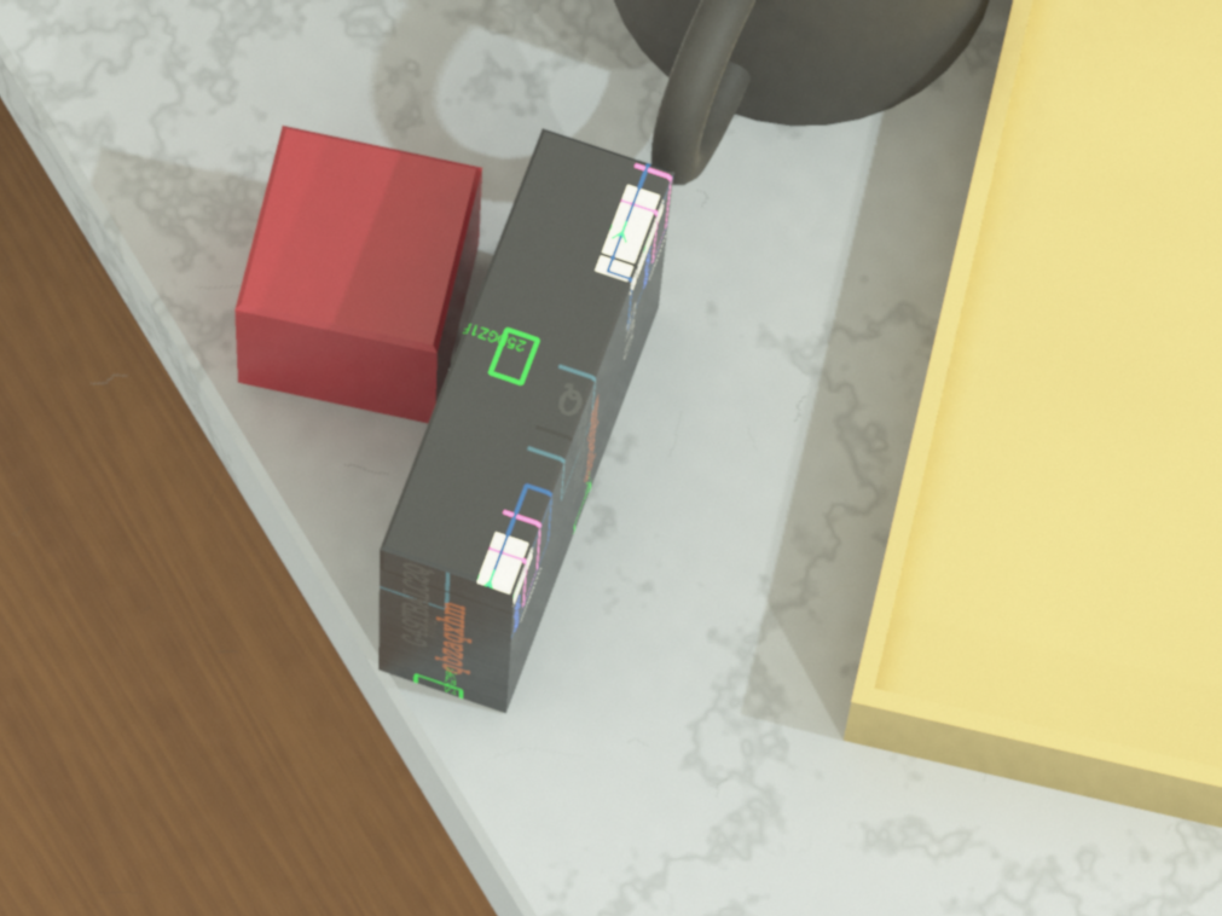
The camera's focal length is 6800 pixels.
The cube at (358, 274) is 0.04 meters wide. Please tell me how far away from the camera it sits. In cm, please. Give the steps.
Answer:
Real size ≈ 4.0 cm (your figure)
Edges: (251, 251), (466, 298)
Size in the image = sqrt((466 - 251)^2 + (298 - 251)^2) = 220 px
Distance = focal length * real size / size in the image = 6800 * 4.0 / 220 = 123.6 cm
